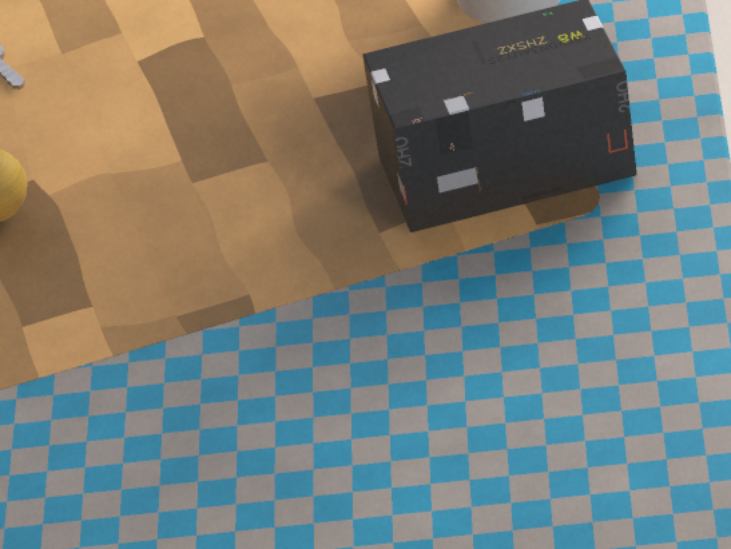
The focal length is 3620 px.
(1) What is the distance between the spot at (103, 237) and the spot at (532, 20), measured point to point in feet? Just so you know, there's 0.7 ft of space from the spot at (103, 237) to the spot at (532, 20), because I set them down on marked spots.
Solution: 0.7 ft
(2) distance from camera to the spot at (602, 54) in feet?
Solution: 5.1 ft
